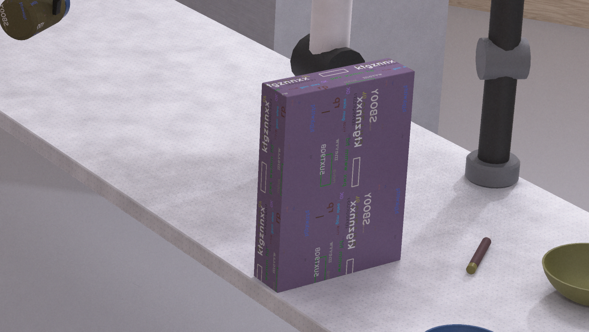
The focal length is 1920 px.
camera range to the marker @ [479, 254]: 2.71 meters
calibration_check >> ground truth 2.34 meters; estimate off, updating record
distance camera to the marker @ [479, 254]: 2.34 meters
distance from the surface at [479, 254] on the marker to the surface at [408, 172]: 0.28 meters
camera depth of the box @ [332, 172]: 2.23 meters
